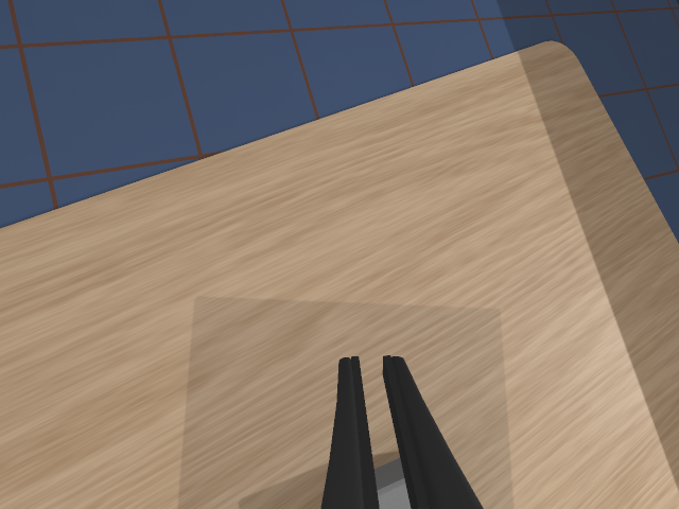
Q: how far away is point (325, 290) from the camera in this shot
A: 159 mm
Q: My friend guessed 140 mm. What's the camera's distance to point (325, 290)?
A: 159 mm
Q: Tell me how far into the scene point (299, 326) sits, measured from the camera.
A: 153 mm
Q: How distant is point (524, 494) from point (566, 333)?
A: 67 mm
